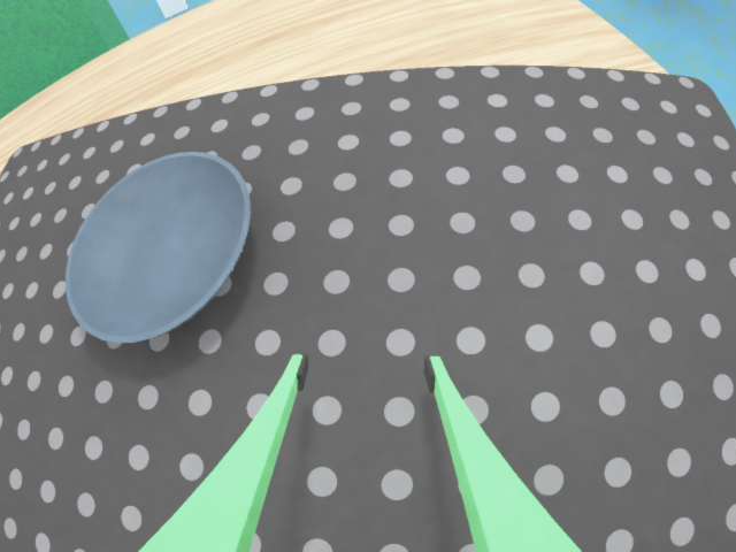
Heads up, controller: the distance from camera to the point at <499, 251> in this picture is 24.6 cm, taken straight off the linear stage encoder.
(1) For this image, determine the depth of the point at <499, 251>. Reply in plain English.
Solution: According to the information above, 24.6 cm.
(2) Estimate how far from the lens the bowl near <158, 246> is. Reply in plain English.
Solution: The depth is 27.9 cm.
